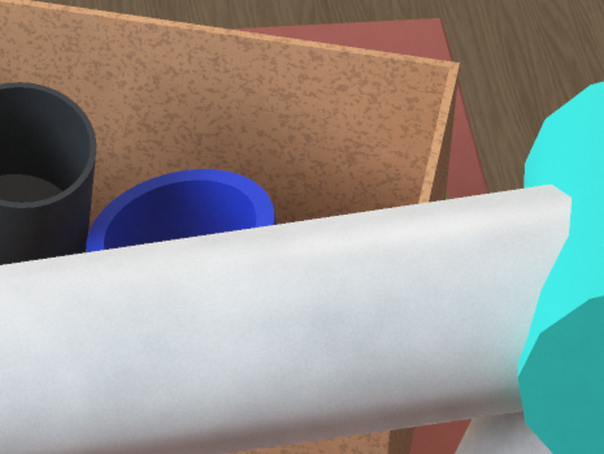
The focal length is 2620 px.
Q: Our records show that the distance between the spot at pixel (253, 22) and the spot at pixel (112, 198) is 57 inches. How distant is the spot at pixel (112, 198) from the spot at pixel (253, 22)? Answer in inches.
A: 57 inches.
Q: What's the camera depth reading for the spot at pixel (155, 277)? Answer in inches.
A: 31.7 inches.
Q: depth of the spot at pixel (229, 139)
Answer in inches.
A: 54.6 inches.
